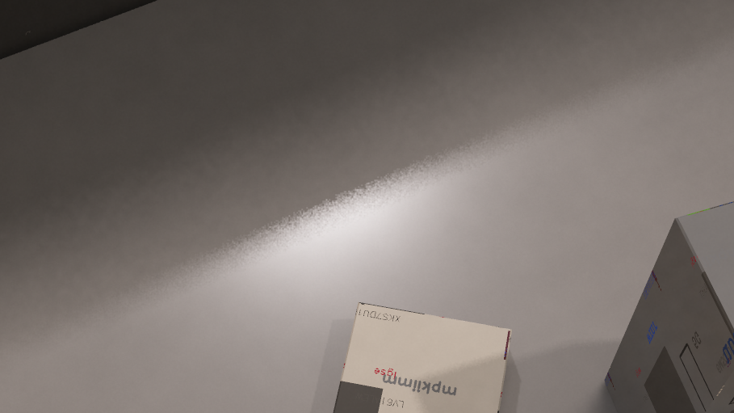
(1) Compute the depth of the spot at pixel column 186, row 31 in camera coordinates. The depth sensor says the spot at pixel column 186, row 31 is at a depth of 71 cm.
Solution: 71 cm
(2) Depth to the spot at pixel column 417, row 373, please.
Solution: 57.5 cm
